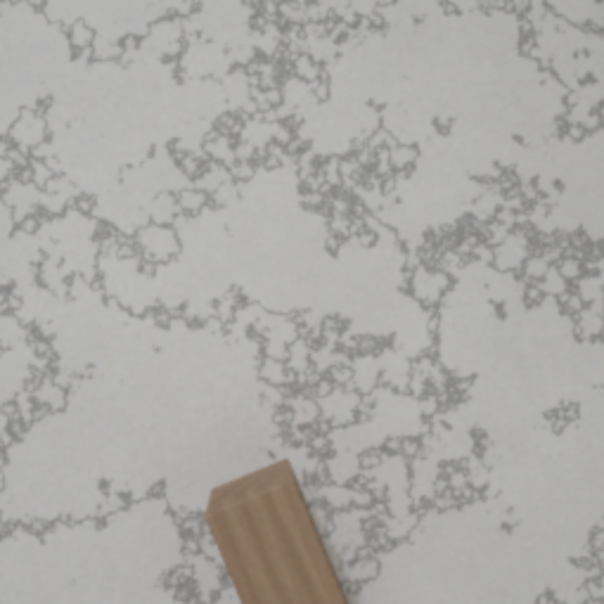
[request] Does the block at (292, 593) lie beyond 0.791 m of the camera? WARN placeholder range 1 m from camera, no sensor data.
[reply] no
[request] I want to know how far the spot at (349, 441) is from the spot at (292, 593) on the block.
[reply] around 0.074 m
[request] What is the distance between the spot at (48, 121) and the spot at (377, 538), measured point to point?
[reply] around 0.215 m
